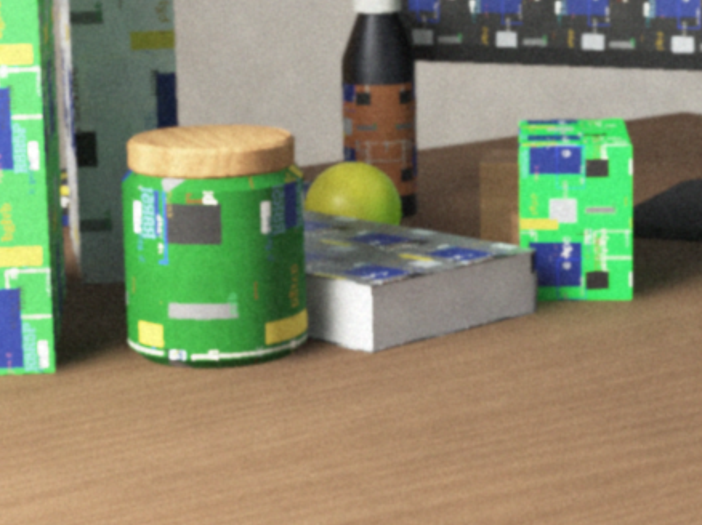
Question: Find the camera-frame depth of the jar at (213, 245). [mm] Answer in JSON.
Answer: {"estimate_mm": 1176}

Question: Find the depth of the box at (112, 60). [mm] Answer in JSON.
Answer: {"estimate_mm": 1370}

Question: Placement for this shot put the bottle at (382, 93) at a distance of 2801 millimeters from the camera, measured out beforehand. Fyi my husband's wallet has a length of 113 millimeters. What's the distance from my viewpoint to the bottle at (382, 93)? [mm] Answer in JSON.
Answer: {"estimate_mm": 2801}

